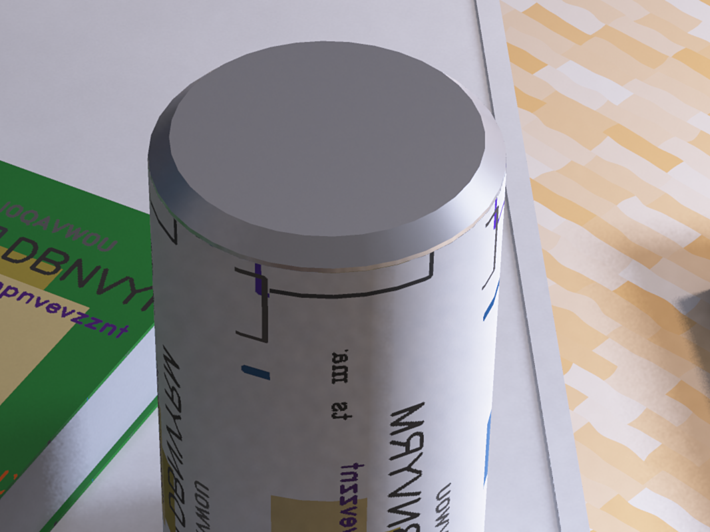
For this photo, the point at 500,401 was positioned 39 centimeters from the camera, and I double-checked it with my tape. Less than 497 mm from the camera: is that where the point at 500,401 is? Yep
